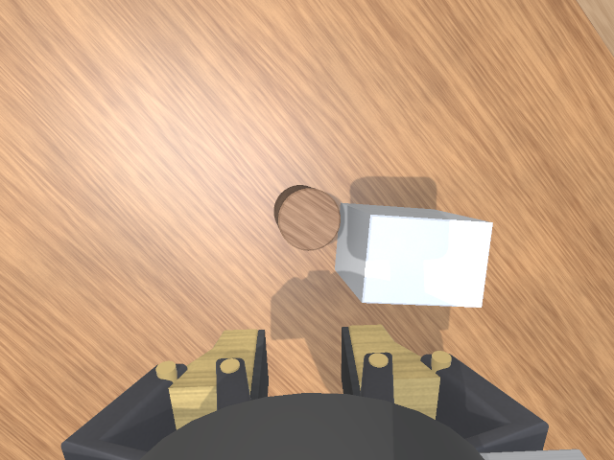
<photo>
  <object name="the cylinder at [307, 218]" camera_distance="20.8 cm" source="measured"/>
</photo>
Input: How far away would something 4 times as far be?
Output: Going by the figure you gave, it's 83.2 cm.
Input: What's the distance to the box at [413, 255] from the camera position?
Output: The camera is 19.3 cm from the box at [413, 255].
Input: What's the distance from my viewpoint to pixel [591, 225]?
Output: 27.5 cm from the camera.
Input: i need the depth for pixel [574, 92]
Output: That's 26.2 cm.
